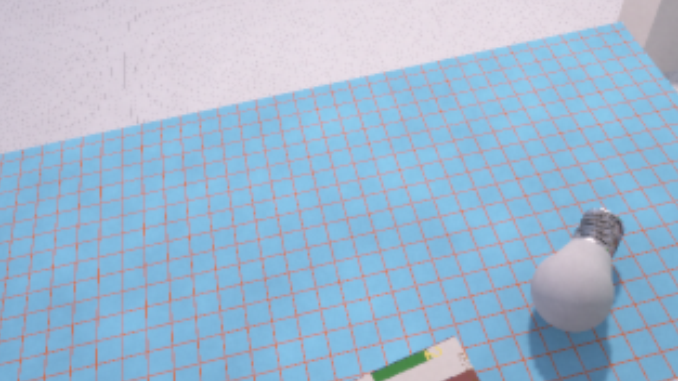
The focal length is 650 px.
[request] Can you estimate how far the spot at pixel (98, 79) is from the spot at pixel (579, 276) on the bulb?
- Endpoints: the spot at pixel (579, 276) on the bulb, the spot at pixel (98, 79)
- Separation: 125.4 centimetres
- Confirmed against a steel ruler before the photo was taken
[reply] 125.4 centimetres
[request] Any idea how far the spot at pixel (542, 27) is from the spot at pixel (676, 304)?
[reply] 113.4 centimetres
